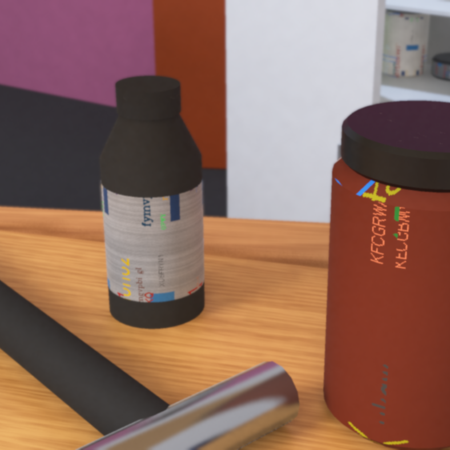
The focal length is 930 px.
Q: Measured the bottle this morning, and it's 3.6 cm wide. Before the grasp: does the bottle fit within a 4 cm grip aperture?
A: Yes
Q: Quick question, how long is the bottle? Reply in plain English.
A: 9.4 cm end to end.
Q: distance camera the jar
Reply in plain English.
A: That's 25.7 cm.
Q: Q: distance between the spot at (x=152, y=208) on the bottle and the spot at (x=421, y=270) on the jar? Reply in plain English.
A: Straight line: 11.5 cm.
